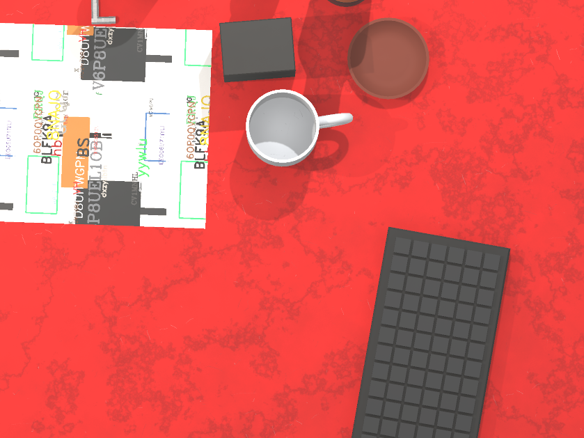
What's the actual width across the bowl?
0.3 ft.
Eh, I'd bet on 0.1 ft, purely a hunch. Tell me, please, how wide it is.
0.3 ft.
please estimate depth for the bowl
11.9 ft.
